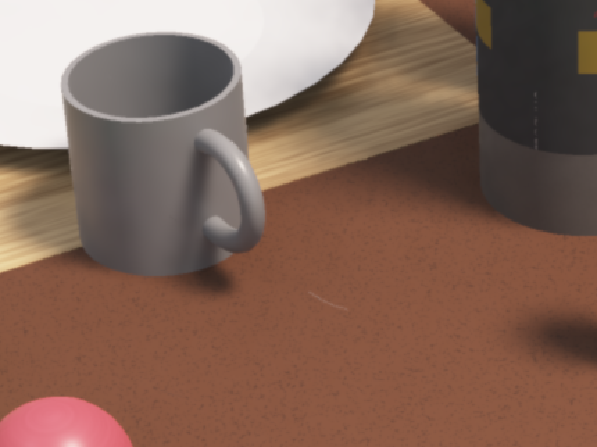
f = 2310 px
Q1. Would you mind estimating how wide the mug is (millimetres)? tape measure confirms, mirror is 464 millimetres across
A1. Something like 74 millimetres.

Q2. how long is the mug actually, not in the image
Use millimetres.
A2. I make the mug about 106 millimetres.

